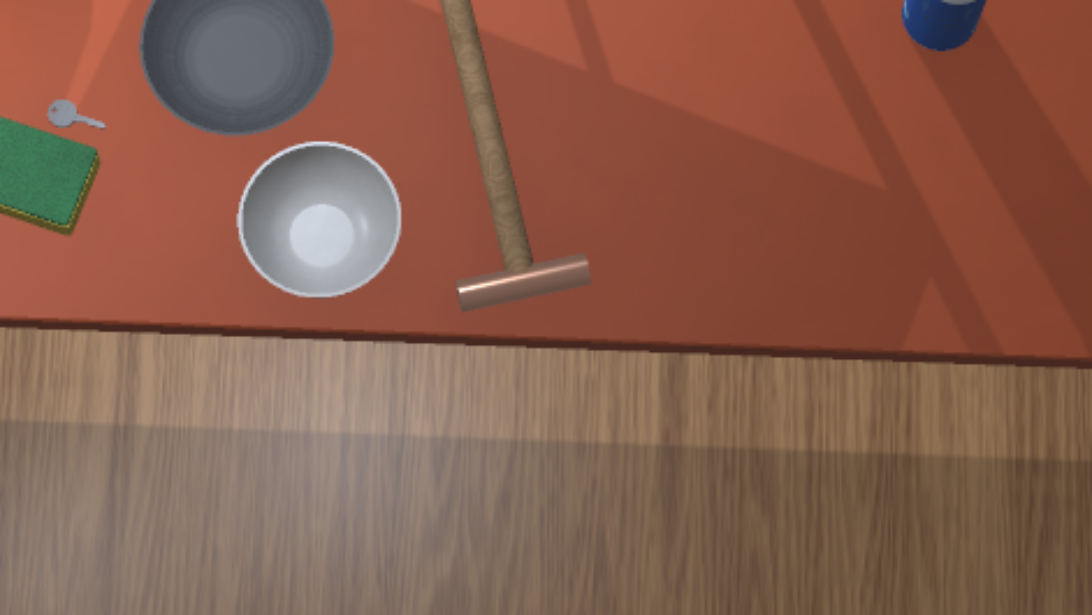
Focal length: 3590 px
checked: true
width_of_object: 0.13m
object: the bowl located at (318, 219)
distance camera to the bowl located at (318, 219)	2.95m
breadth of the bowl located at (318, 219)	0.13m
